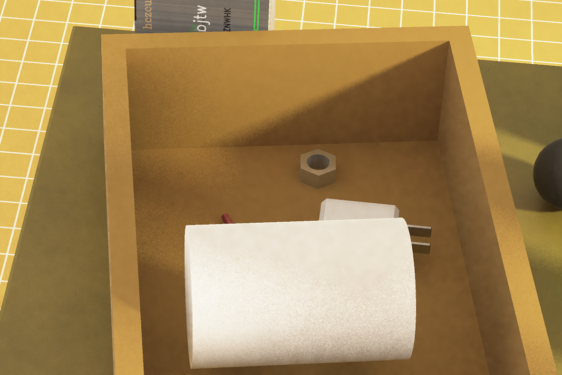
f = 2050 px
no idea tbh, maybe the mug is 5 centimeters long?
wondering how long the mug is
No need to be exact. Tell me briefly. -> 11 centimeters, roughly.
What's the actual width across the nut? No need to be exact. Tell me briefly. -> 2 centimeters, roughly.
